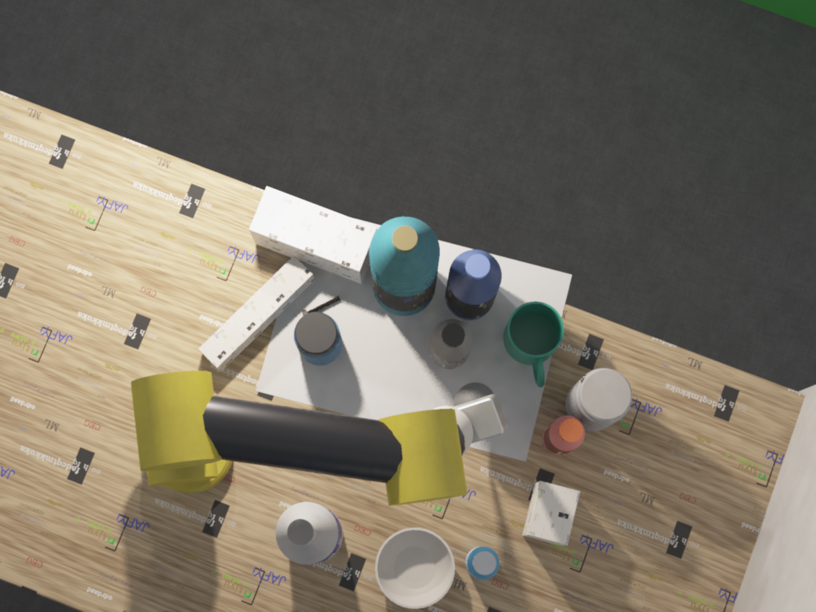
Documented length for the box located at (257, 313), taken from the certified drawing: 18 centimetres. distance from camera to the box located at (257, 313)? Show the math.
Real size ≈ 18.0 cm, as given
Opposite edges: (209, 360), (305, 266)
Size in the image = √((305 − 209)² + (360 − 266)²) = 134 px
Focal length ≈ 1450 px
Depth = focal length × real size / size in the image = 1450 × 18.0 / 134 = 194.8 cm
